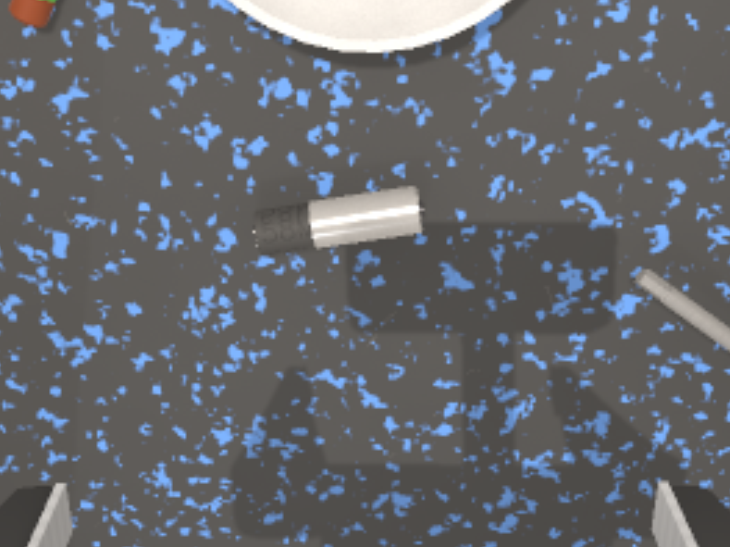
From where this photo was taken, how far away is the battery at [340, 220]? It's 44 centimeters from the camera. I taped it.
44 centimeters
